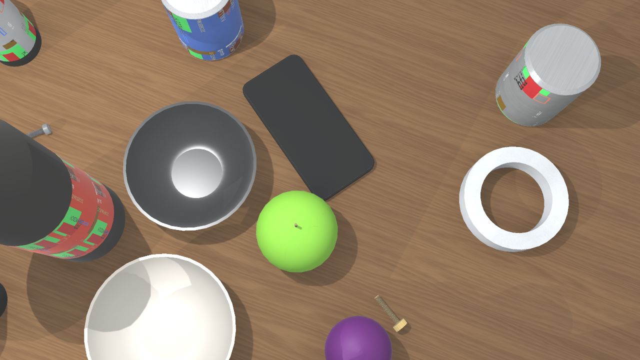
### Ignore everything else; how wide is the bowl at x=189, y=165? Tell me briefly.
Something like 13.6cm.

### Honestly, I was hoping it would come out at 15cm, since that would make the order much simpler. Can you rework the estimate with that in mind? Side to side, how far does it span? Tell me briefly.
Close to 13.6cm.

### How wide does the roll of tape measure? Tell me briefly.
11.4cm or so.

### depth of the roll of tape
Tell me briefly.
Around 68cm.

